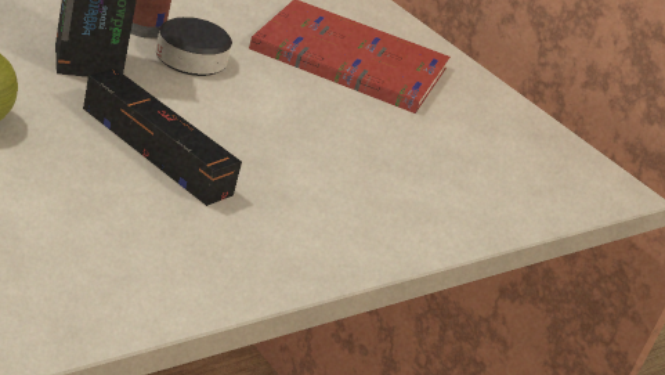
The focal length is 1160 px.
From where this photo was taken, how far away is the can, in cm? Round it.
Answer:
around 130 centimeters
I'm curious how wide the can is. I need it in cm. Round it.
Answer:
around 8 centimeters
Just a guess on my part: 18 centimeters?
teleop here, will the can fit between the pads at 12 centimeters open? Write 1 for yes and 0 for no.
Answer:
1
